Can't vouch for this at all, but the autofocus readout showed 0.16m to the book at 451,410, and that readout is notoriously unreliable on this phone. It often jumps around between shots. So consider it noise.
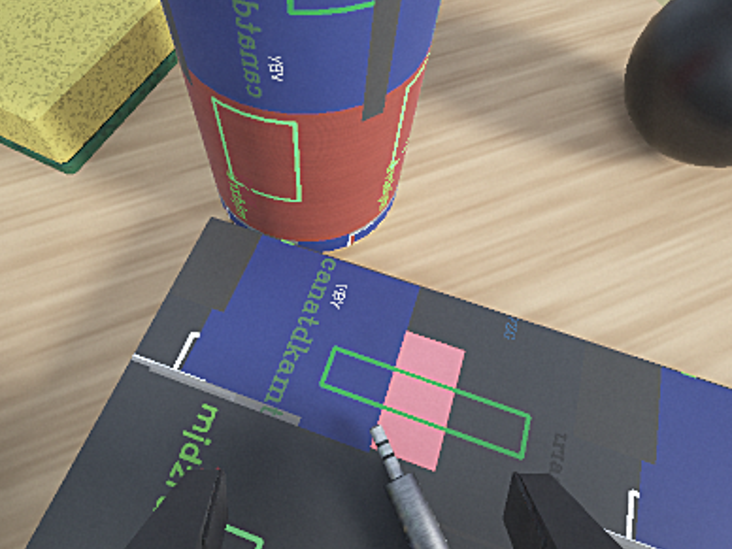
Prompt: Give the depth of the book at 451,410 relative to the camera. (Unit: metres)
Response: 0.143

